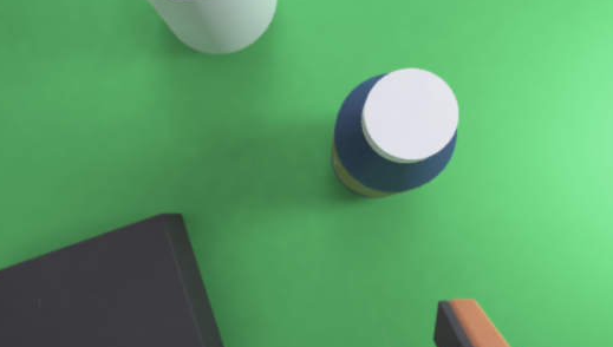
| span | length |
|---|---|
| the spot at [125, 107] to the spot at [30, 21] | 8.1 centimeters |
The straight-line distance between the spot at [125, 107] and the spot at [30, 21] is 8.1 centimeters.
